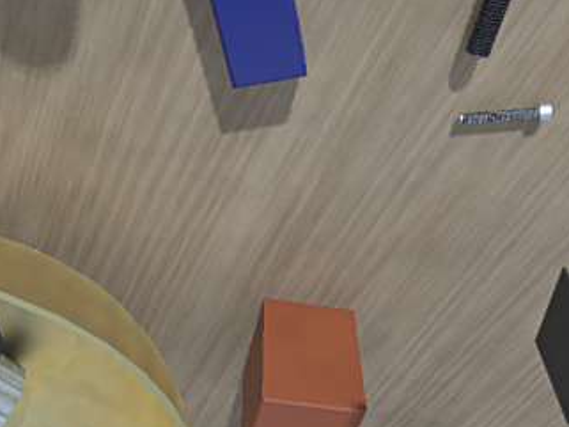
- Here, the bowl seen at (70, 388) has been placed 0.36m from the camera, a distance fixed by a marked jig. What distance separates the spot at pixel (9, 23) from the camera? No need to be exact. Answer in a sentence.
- It's 0.23m away.
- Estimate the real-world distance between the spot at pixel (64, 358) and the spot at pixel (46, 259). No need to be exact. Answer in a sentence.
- It comes to 0.11m.
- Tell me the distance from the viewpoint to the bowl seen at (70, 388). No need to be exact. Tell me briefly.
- 0.36m, as you mentioned.
